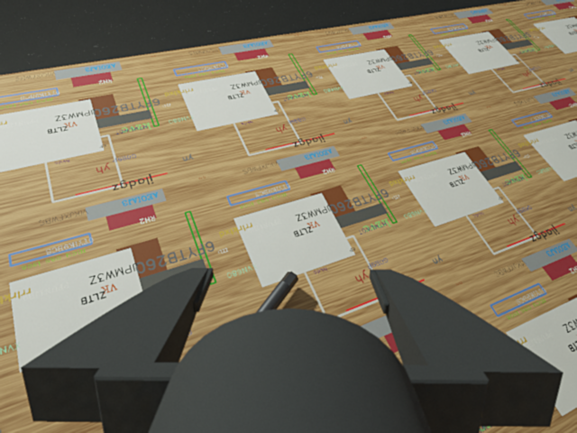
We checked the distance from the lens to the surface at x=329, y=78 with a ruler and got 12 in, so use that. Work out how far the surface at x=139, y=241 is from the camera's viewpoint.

Roughly 8.5 in

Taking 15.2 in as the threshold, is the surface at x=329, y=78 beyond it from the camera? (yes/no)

No

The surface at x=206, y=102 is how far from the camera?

Roughly 10.8 in

